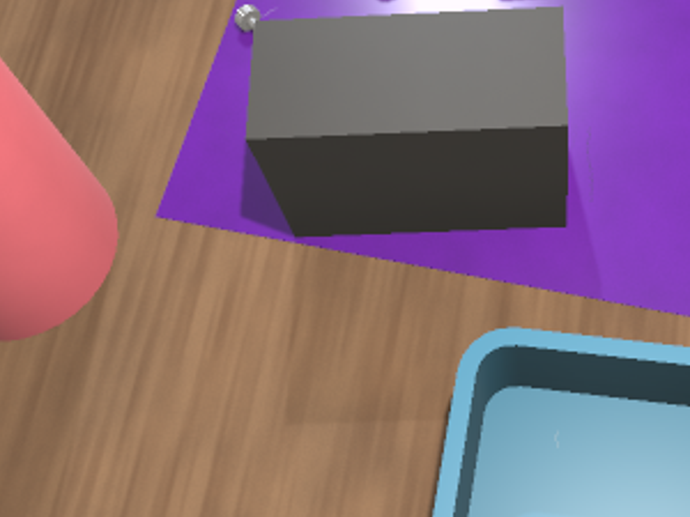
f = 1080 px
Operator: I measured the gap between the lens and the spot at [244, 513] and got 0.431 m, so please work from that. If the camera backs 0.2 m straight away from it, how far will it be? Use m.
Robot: 0.631
